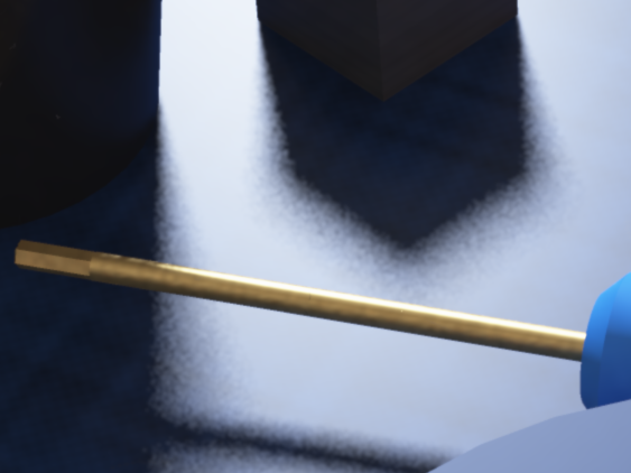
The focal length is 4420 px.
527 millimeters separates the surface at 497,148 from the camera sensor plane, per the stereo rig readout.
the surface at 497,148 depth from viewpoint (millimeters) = 527
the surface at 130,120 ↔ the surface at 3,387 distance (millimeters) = 40
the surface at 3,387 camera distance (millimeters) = 502
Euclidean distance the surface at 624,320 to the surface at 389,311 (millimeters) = 29
